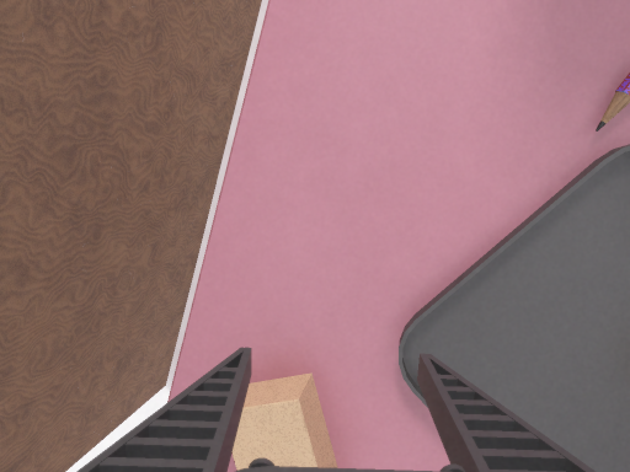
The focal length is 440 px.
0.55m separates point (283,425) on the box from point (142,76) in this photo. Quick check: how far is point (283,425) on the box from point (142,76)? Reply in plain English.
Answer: It comes to 0.55m.
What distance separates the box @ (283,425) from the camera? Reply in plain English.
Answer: Depth: 0.231m.
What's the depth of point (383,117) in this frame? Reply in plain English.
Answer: It's 0.23m away.
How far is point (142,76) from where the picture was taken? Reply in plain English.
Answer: The depth is 0.618m.
